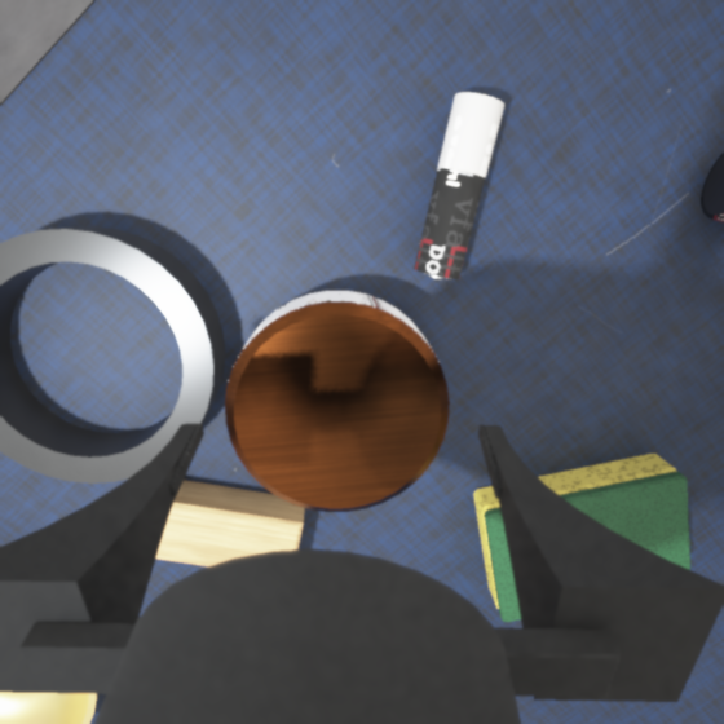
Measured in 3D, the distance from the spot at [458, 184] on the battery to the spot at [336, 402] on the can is 3.6 inches.
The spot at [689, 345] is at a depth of 9.5 inches.
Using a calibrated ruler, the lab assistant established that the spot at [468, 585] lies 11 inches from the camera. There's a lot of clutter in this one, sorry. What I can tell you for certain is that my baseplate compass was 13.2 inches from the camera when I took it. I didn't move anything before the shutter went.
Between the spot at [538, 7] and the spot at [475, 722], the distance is 9.2 inches.
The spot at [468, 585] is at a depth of 11 inches.
